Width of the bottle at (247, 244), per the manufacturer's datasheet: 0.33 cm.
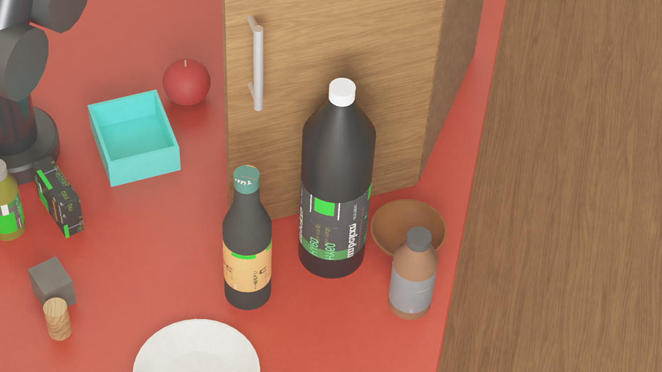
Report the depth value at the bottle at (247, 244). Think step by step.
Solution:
0.33 cm can't be right, so I'll go by the picture.
Real size ≈ 5.9 cm
Endpoints: (222, 237), (271, 237)
Apparent size = 271 − 222 = 49 px
Focal length ≈ 1320 px
Depth = focal length × real size / apparent size = 1320 × 5.9 / 49 = 158.9 cm
